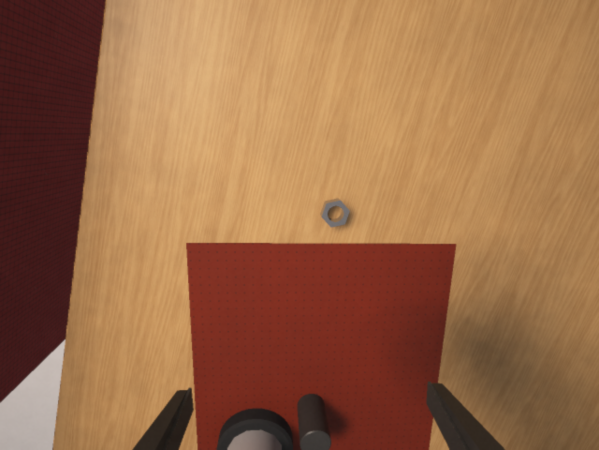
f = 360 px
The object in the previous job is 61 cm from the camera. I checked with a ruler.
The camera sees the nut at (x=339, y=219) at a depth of 37 cm.
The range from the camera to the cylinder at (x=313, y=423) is 39 cm.
